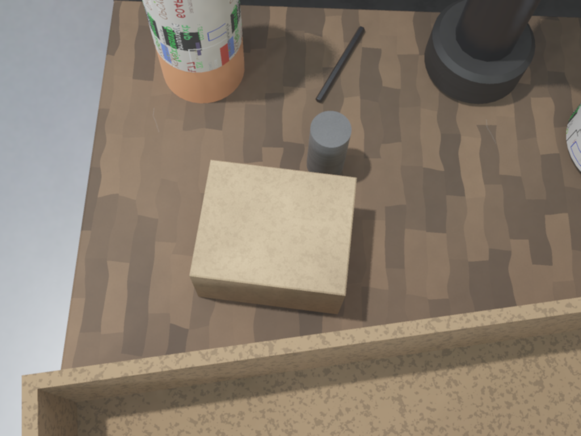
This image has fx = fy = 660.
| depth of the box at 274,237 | 39.2 centimeters |
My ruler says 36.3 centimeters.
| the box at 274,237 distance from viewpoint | 36.3 centimeters |
